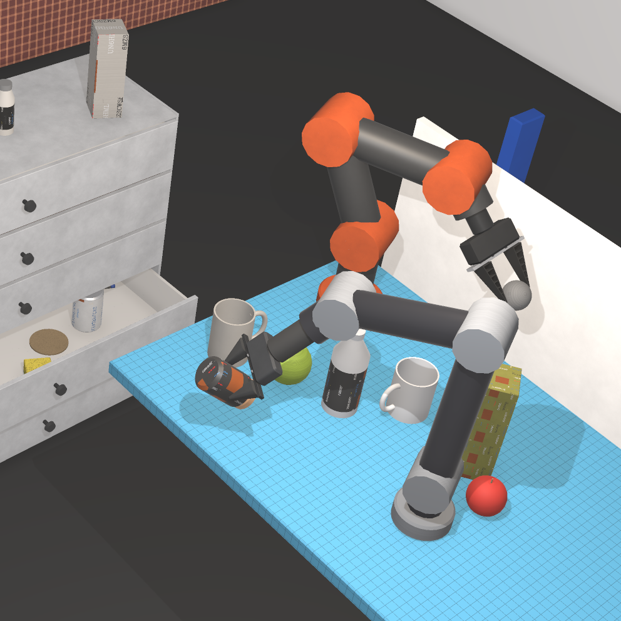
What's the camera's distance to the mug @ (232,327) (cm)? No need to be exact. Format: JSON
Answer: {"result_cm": 248}
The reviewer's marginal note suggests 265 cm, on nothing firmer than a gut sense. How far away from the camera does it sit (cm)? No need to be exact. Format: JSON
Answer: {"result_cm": 248}
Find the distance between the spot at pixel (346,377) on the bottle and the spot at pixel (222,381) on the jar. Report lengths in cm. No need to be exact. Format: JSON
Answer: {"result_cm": 26}
